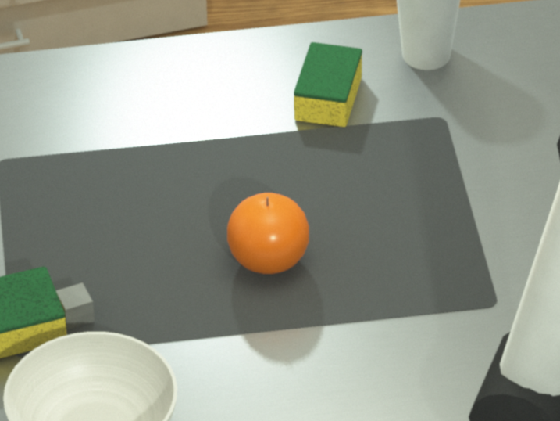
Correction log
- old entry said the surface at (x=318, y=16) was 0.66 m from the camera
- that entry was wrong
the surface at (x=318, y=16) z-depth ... 3.91 m
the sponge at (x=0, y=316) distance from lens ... 2.44 m
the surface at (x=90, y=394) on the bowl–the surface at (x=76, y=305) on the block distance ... 0.1 m
